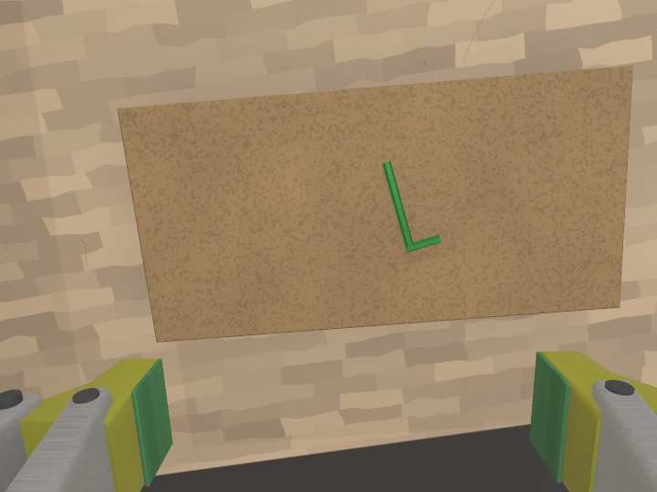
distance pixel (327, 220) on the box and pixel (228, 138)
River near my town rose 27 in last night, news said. 2.3 in
